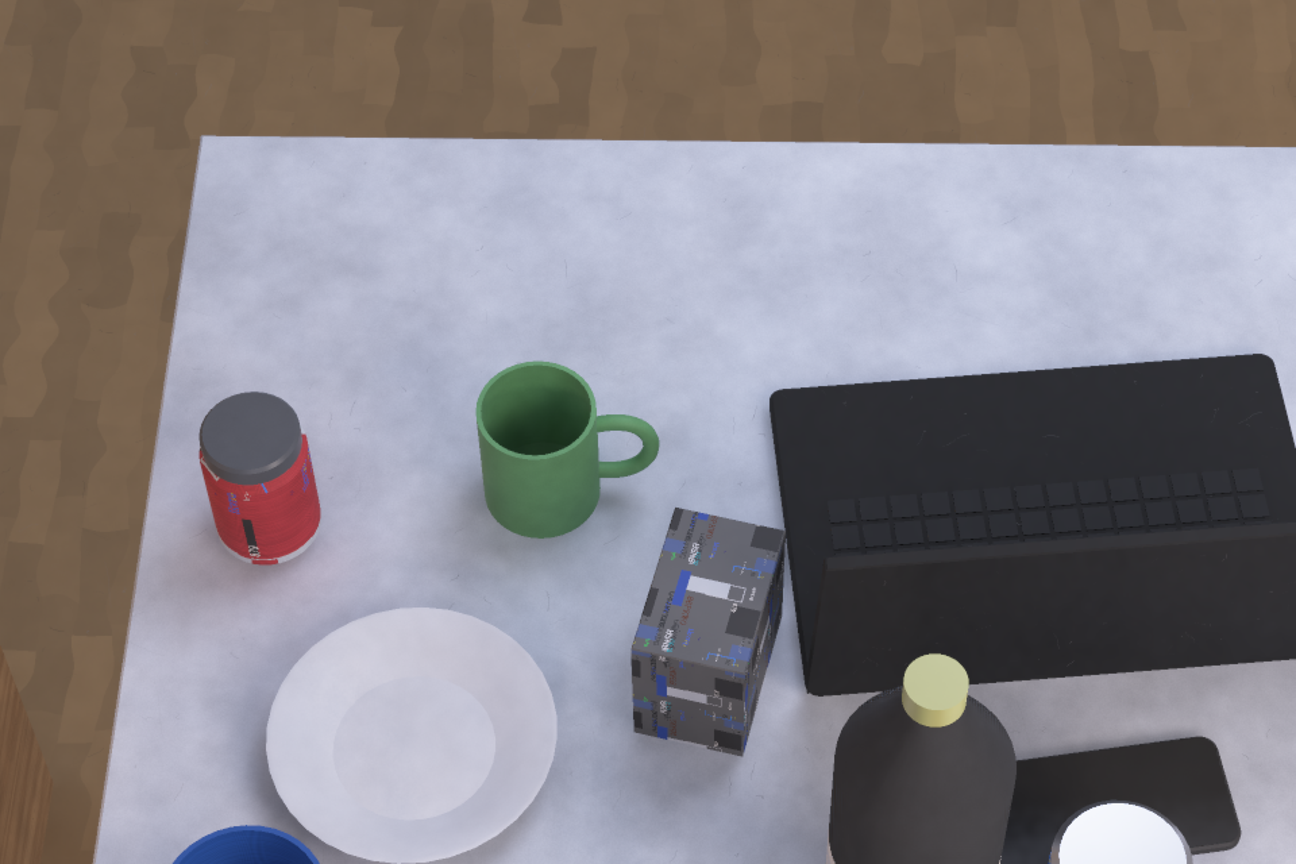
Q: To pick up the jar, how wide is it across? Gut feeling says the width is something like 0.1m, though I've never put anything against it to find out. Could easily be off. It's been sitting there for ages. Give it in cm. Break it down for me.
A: Distance from the camera ~ 169.8 cm
Edges: (206, 488), (312, 467)
Size in the image = sqrt((312 - 206)**2 + (488 - 467)**2) = 108 px
Focal length ~ 2920 px
Actual size = distance from the camera * size in the image / focal length = 169.8 * 108 / 2920 = 6.3 cm
